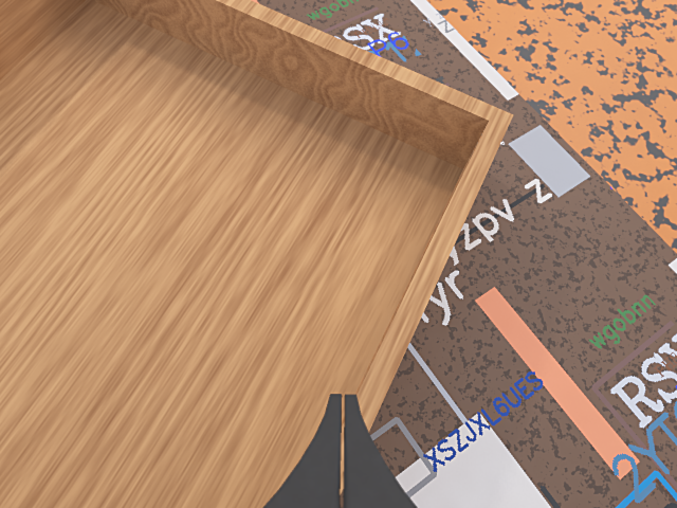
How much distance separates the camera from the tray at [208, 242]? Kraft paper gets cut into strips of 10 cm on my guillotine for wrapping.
The depth is 21 cm.

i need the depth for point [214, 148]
It's about 22.8 cm away.

